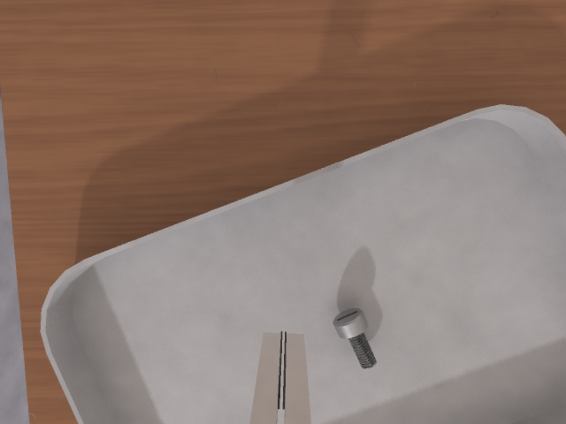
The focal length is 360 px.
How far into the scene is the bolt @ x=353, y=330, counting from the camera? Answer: Around 20.1 cm.
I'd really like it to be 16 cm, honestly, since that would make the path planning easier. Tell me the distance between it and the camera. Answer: Around 20.1 cm.
